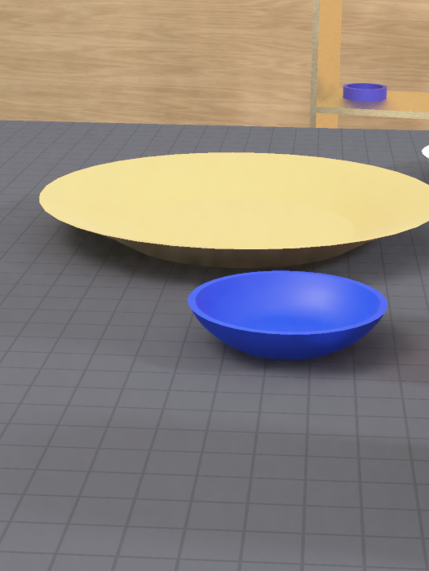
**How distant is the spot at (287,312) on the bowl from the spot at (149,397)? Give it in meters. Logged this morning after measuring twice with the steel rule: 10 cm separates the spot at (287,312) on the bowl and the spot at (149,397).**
0.1 meters.

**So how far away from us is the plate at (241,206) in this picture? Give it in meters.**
0.722 meters.

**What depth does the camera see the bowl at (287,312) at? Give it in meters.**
0.54 meters.

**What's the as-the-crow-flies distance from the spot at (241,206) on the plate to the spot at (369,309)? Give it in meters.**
0.218 meters.

